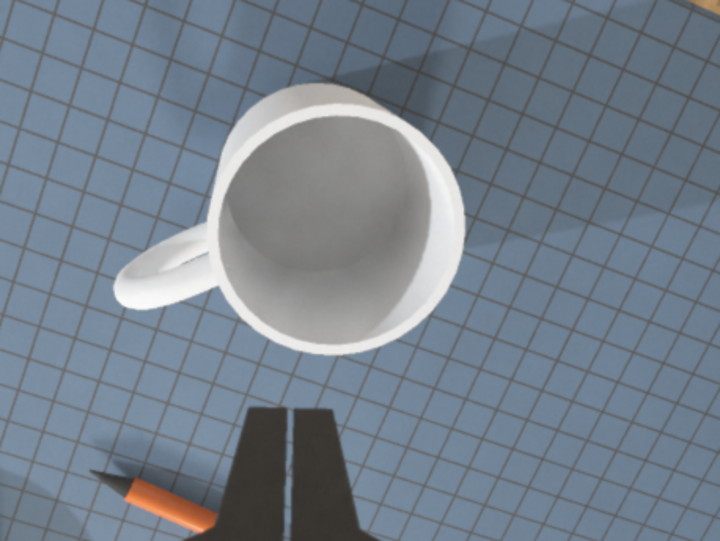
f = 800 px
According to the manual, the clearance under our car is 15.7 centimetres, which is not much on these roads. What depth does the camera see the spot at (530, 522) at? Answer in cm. 35.2 centimetres
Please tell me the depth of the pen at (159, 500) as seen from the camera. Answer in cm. 31.7 centimetres
